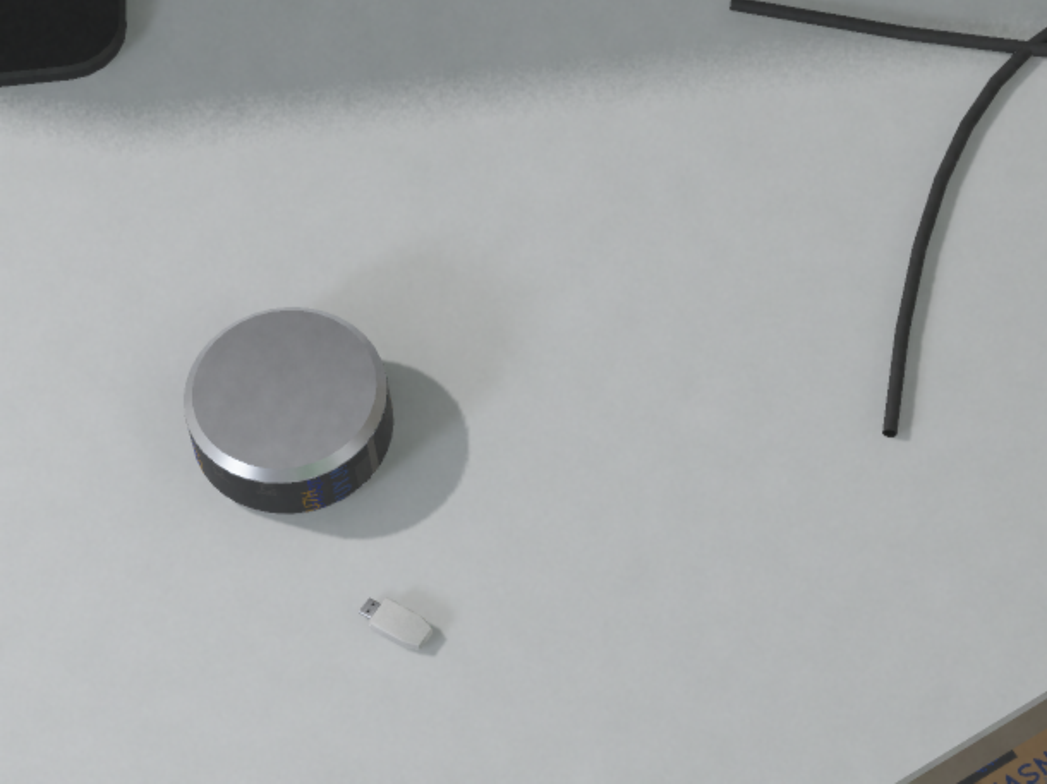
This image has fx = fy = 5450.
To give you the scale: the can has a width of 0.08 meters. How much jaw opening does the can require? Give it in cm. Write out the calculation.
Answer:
Physical size = 8.0 cm (given)
So the width is 8.0 cm.
